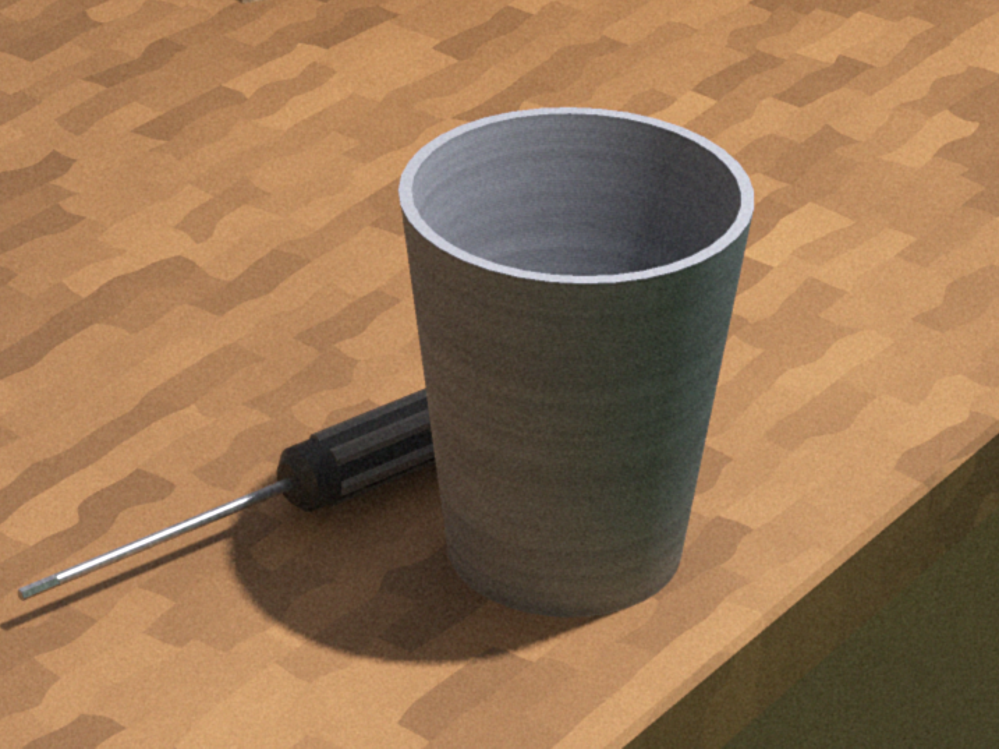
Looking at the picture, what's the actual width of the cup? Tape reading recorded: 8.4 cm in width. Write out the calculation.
Actual span ≈ 8.4 cm (as stated)
There's nothing to calculate: the width is 8.4 cm.
